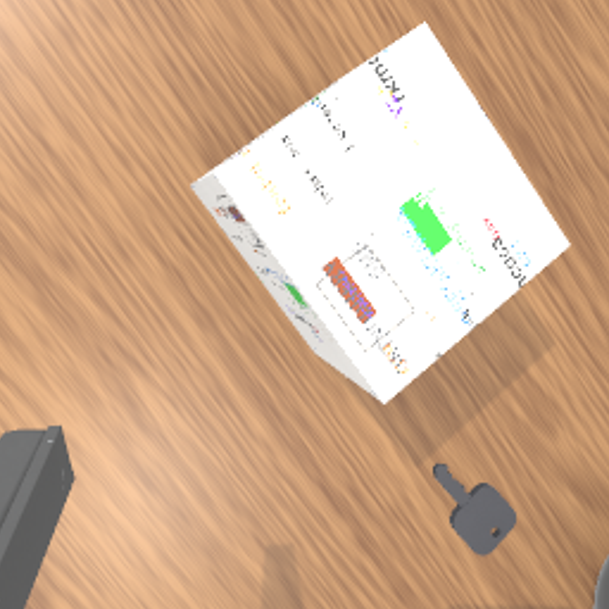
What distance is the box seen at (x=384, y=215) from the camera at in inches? about 8 in
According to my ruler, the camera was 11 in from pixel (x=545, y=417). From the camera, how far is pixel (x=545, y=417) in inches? 11 in
